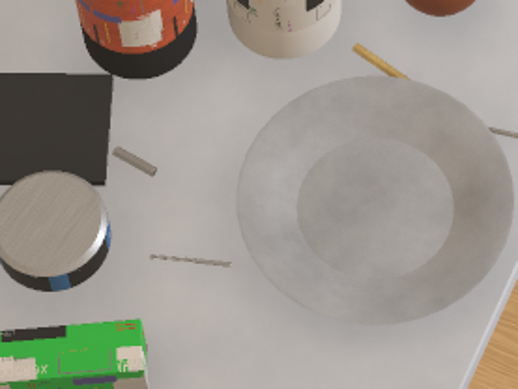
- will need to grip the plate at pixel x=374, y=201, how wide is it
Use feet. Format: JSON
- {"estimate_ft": 0.7}
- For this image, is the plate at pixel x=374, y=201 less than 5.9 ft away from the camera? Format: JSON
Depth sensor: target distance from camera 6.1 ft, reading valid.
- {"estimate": false}
